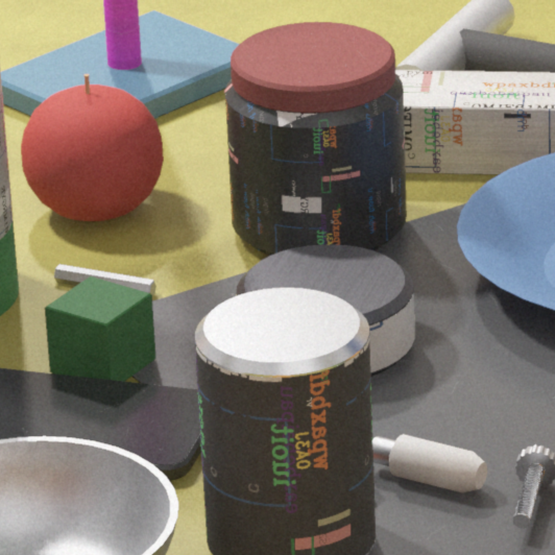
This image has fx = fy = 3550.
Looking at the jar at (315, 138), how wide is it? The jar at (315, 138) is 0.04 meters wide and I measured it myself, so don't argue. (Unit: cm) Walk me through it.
Real size ≈ 4.0 cm (given)
There's nothing to calculate: the width is 4.0 cm.
